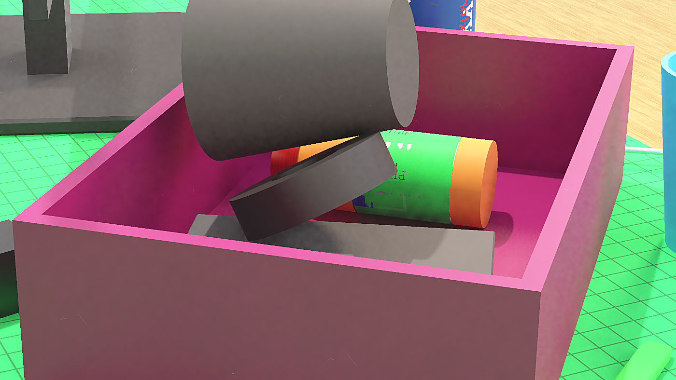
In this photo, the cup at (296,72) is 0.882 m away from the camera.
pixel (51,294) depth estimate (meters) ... 0.786
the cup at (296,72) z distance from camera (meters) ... 0.882
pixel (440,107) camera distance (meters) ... 1.115
